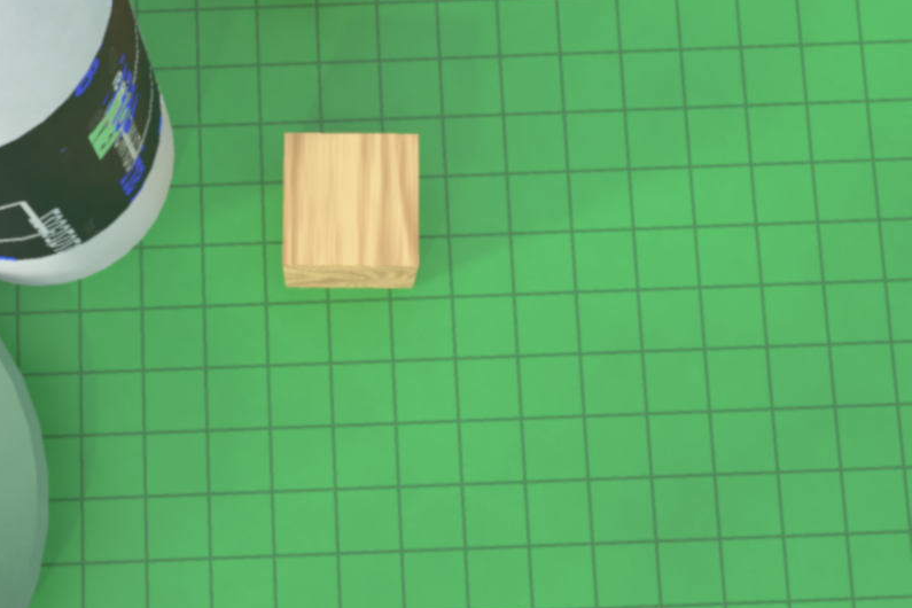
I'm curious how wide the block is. around 36 mm
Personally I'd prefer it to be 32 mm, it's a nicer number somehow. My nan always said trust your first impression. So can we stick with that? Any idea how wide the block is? around 36 mm
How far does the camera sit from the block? around 480 mm
